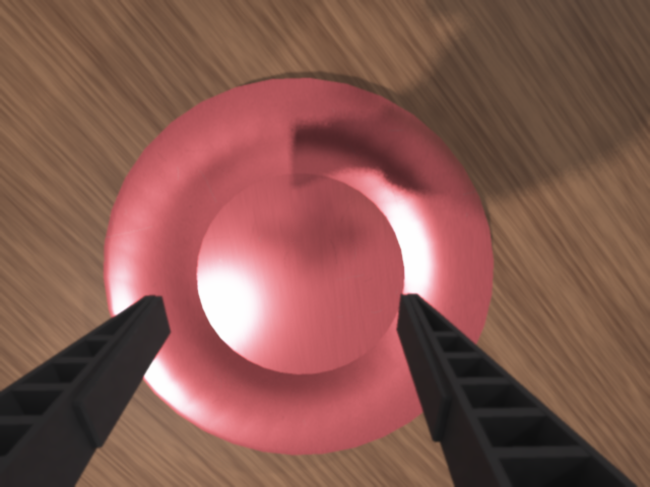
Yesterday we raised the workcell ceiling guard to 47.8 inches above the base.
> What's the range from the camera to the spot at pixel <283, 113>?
I'd estimate 6.3 inches.
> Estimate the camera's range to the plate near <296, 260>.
7.2 inches.
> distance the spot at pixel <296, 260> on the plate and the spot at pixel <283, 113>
approx 3 inches
